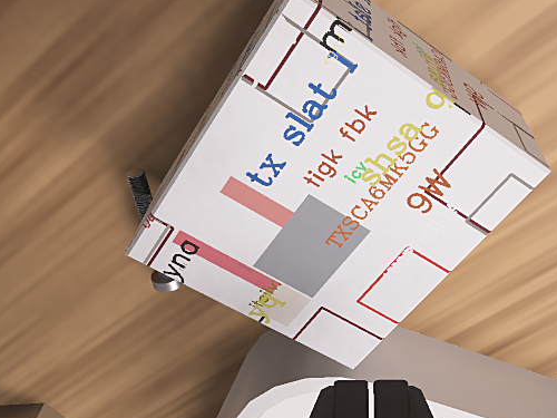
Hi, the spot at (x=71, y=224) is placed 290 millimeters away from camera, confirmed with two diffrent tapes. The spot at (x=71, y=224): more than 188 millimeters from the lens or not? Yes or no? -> Yes.
